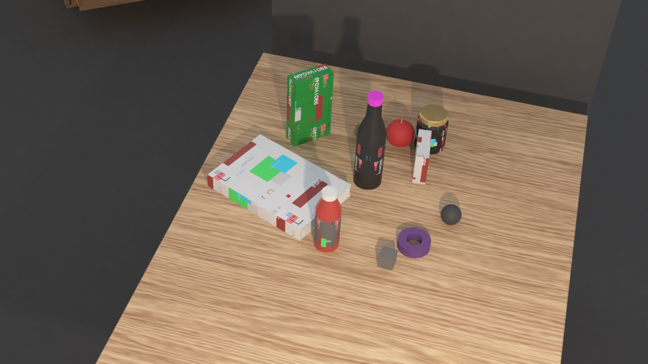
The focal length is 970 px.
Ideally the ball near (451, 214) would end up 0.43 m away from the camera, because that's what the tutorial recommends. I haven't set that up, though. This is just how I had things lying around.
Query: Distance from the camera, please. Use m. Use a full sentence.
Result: Measured from the camera, the ball near (451, 214) is 1.96 m away.
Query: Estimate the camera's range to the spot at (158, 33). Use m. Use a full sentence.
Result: The spot at (158, 33) has a depth from the camera of 3.52 m.
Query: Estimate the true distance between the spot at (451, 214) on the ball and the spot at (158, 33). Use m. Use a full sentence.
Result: The distance from the spot at (451, 214) on the ball to the spot at (158, 33) is 1.88 m.
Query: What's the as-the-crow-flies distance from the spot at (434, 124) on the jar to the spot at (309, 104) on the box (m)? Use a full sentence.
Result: The distance from the spot at (434, 124) on the jar to the spot at (309, 104) on the box is 0.27 m.
